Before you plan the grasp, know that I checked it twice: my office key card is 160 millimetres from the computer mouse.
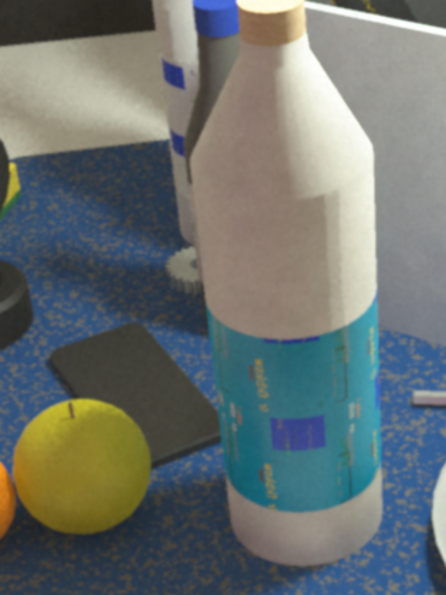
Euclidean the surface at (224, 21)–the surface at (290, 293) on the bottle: 237 millimetres
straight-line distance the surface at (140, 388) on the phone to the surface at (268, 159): 301 millimetres
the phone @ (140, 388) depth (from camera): 916 millimetres
